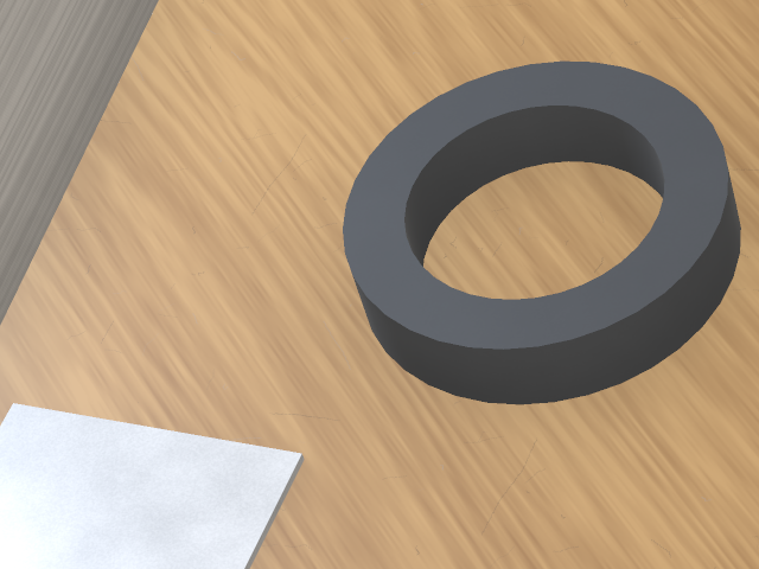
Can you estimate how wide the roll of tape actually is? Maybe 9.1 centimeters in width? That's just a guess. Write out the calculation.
Distance from the camera ~ 99.2 cm
Edge pixels: (359, 294), (728, 171)
Size in the image = sqrt((728 - 359)**2 + (294 - 171)**2) = 389 px
Focal length ~ 3490 px
Physical size = distance from the camera * size in the image / focal length = 99.2 * 389 / 3490 = 11.1 cm
